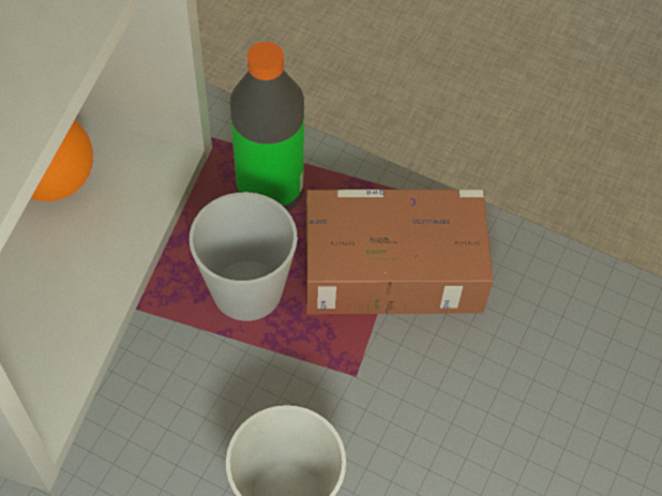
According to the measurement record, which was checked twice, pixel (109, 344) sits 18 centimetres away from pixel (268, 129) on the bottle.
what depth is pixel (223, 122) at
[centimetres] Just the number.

86.8

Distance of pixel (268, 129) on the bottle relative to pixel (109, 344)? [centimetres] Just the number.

18

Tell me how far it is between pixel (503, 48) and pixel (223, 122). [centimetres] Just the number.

95.7

